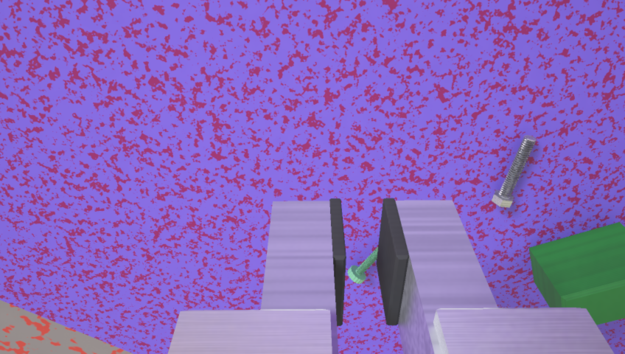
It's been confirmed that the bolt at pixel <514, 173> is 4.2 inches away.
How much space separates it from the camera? 4.2 inches
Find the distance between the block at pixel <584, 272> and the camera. 4.4 inches
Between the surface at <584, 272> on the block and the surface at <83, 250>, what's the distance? 5 inches
